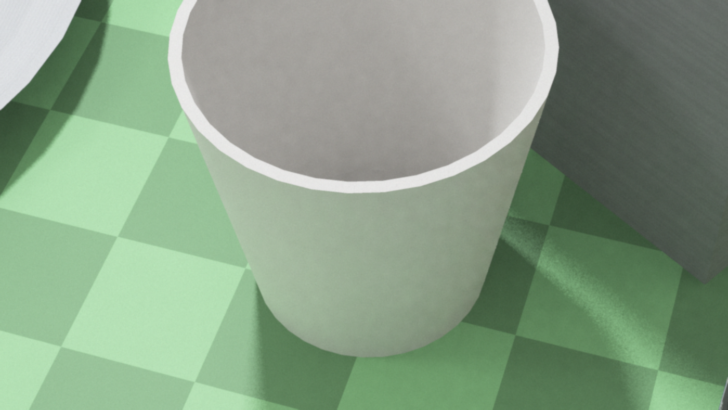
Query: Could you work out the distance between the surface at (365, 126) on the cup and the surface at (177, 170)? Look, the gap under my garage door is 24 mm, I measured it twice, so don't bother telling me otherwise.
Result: About 57 mm.
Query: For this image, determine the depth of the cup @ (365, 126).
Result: About 431 mm.
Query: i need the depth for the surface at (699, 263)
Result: About 416 mm.
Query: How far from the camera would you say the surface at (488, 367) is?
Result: About 406 mm.
